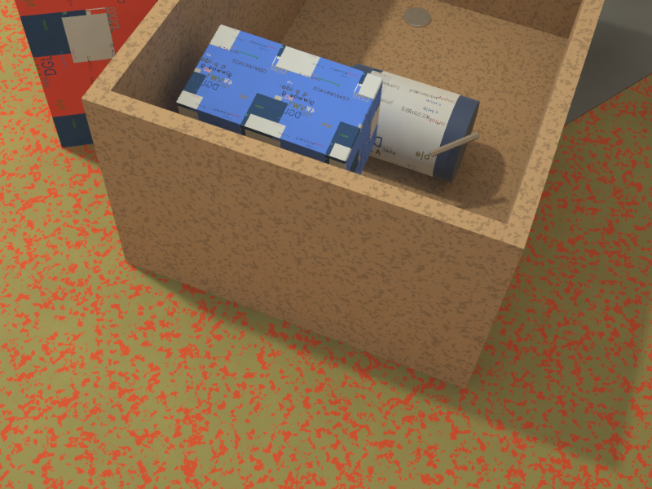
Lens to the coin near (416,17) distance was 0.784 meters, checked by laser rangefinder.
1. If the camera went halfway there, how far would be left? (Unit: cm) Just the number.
39.2
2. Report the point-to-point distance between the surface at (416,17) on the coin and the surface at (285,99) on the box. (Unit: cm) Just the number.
28.9
